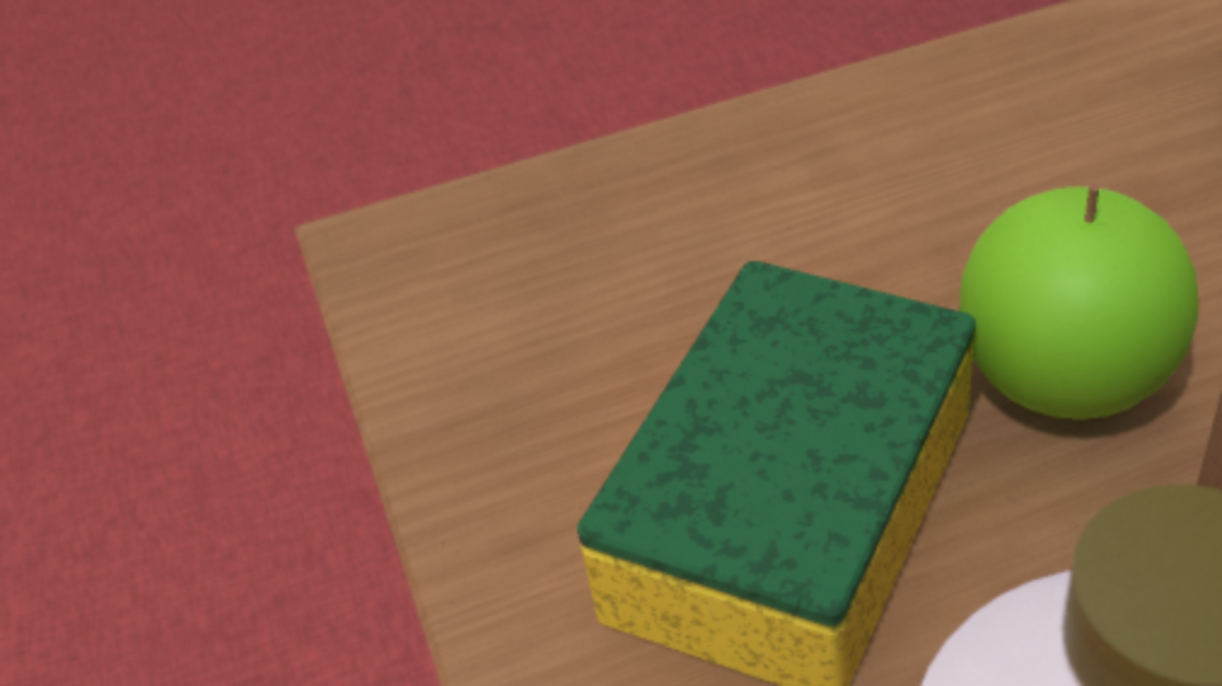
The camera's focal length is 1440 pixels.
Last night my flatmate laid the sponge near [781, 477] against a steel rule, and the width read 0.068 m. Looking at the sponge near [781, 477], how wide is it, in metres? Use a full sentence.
Measured across, the sponge near [781, 477] comes to 0.068 m.

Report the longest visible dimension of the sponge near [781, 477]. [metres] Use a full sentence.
The true length of the sponge near [781, 477], not its pixel size, is 0.102 m.

